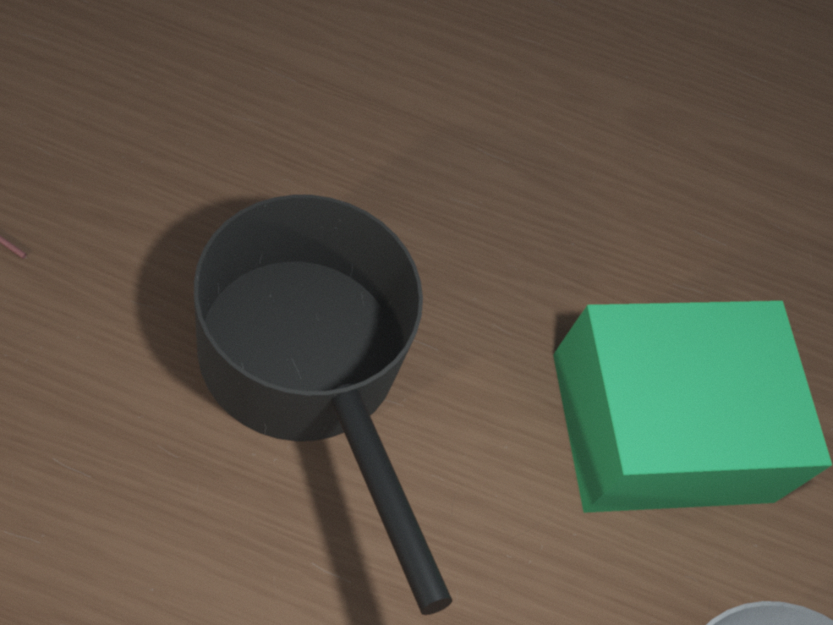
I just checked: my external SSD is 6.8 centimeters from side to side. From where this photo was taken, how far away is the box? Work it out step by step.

Physical size ≈ 18.4 cm
Edge pixels: (563, 410), (811, 397)
Size in the image = √((811 - 563)² + (410 - 397)²) = 248 px
Focal length ≈ 1070 px
Distance from the camera = focal length · physical size / size in the image = 1070 · 18.4 / 248 = 79.4 cm
